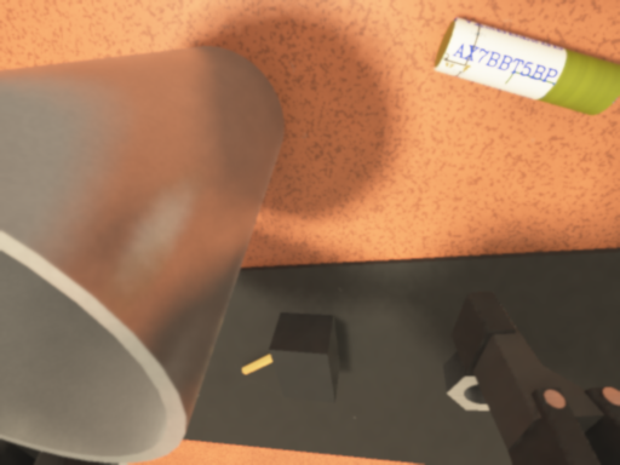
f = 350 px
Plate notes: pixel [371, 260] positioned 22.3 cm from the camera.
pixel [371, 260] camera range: 22.3 cm
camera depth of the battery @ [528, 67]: 13 cm
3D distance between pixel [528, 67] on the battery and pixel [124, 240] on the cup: 14.8 cm
